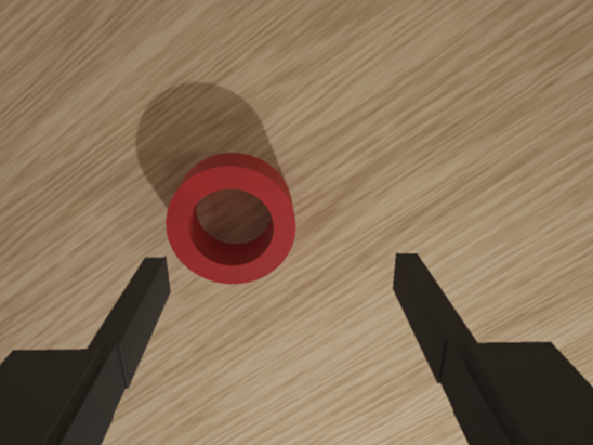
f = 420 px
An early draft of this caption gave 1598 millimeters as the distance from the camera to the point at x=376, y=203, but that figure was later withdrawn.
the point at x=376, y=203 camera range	178 millimeters
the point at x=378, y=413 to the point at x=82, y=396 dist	195 millimeters
